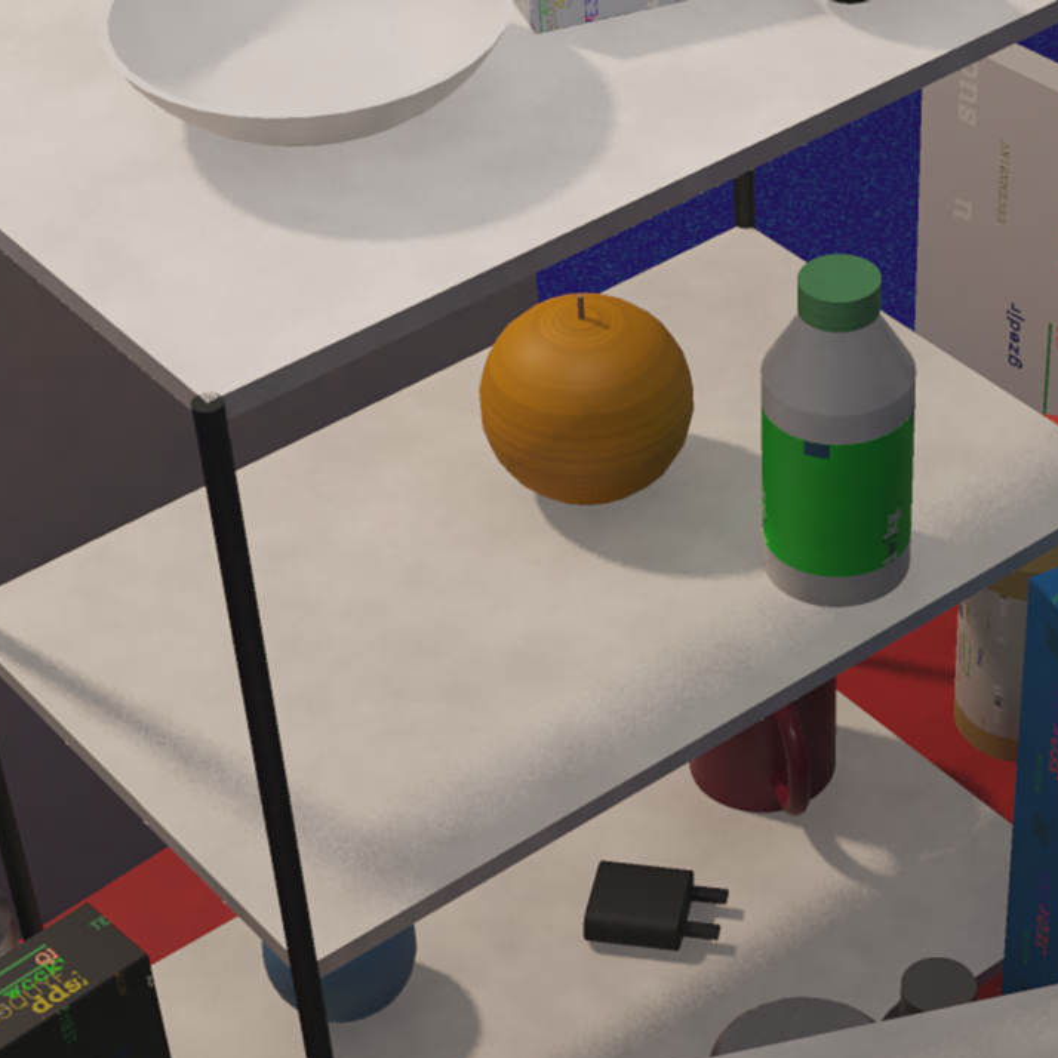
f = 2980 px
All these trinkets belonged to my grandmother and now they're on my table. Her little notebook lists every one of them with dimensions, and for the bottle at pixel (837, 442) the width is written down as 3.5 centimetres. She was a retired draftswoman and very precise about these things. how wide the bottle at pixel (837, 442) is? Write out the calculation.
True span = 3.5 cm (as stated)
There's nothing to calculate: the width is 3.5 cm.
